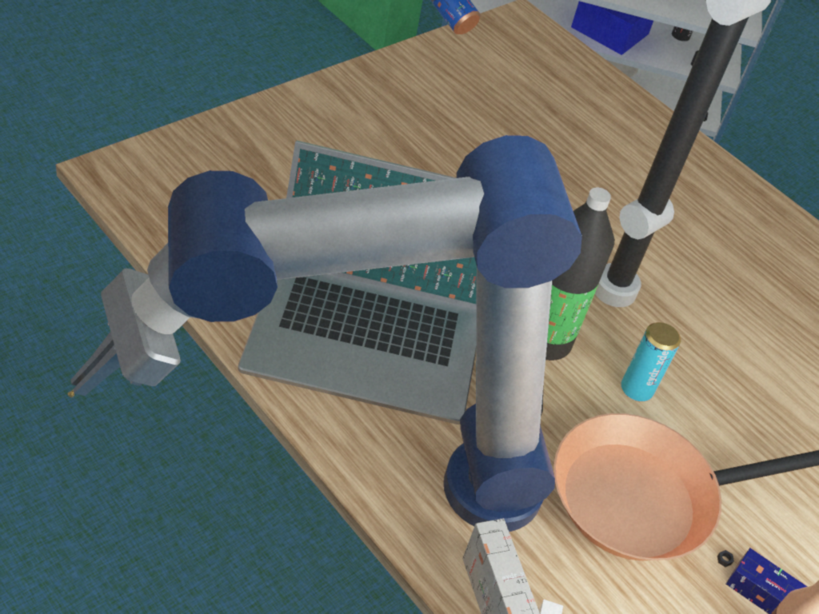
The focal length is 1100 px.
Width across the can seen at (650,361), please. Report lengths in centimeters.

5

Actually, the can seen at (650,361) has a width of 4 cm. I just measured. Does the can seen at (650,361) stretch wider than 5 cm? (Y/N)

N.

